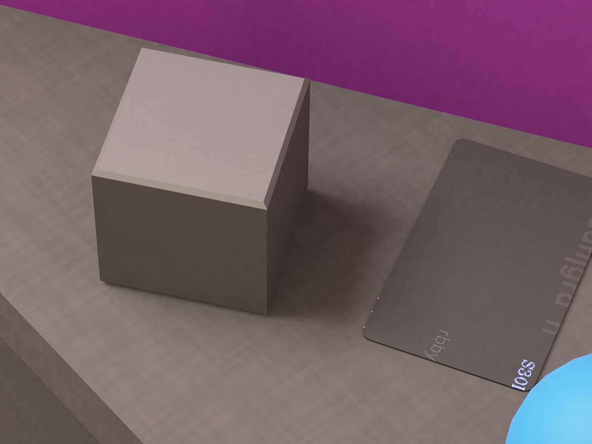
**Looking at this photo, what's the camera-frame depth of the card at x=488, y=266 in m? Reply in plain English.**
0.741m from the camera.

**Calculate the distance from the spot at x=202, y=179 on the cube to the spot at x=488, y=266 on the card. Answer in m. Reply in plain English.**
It's about 0.101m.

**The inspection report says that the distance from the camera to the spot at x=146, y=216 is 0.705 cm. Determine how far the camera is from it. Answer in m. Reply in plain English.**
It looks closer to 0.705m, so I'd double-check that 0.705 cm.

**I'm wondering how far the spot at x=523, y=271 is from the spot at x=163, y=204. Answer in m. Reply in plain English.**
About 0.116m.

